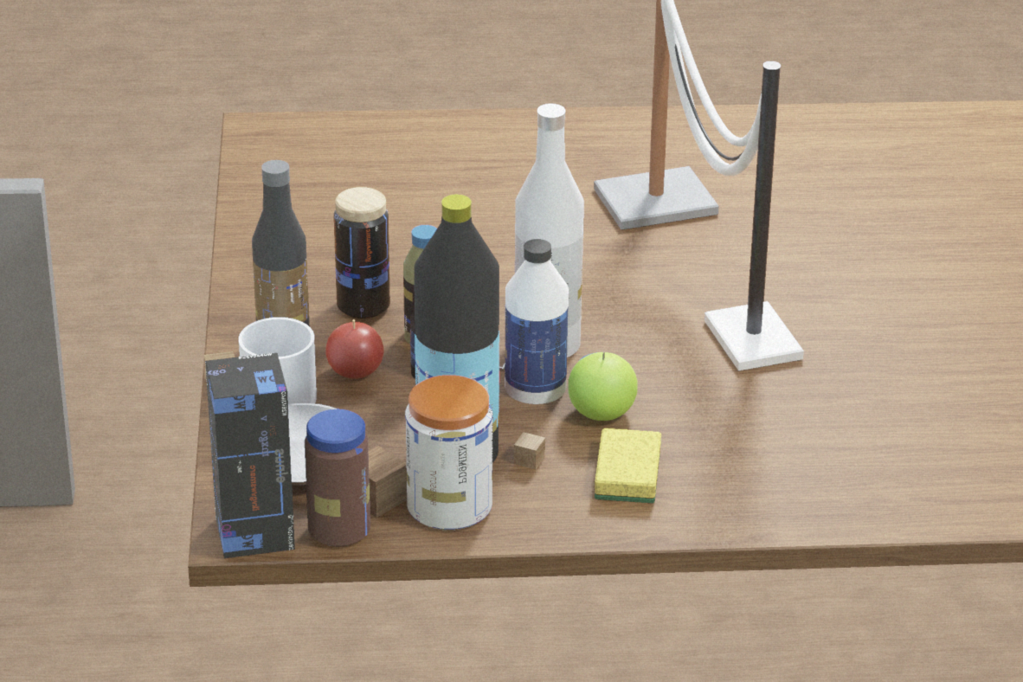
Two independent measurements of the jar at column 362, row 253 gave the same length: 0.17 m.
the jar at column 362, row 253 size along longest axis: 0.17 m
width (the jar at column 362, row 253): 0.07 m
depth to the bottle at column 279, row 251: 3.3 m
